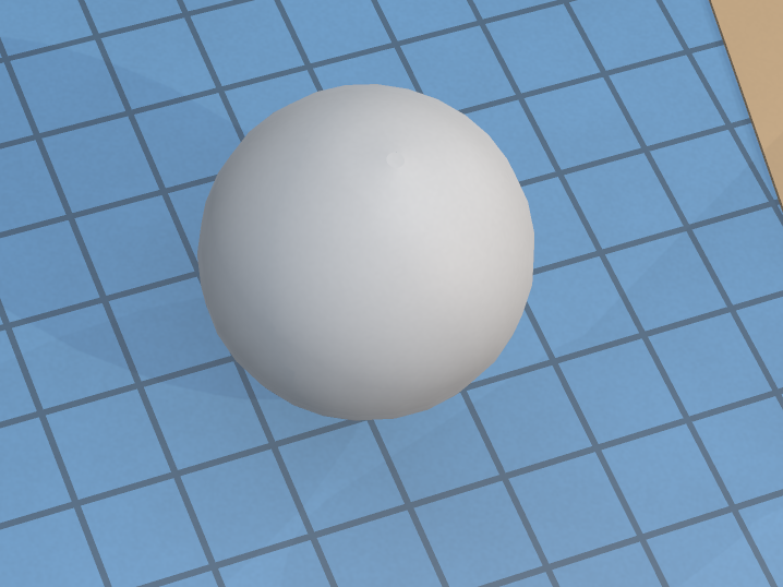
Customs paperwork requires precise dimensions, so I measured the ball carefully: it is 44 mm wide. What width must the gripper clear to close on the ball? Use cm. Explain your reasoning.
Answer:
Actual size = 4.4 cm, as given
No estimate is needed, so the answer is 4.4 cm.
